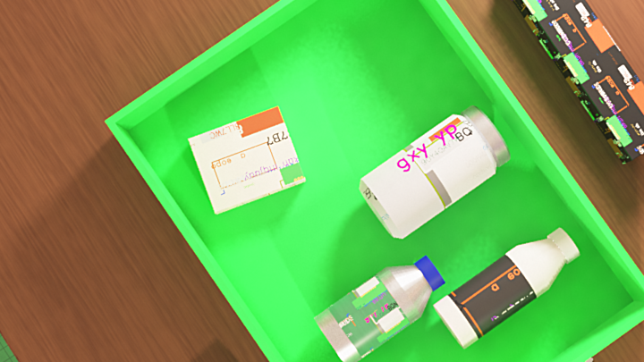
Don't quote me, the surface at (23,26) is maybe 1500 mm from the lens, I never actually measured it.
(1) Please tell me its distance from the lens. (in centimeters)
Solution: Its depth is about 124.8 cm.
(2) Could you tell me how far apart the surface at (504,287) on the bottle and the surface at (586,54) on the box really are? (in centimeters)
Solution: About 21.9 cm, straight-line.
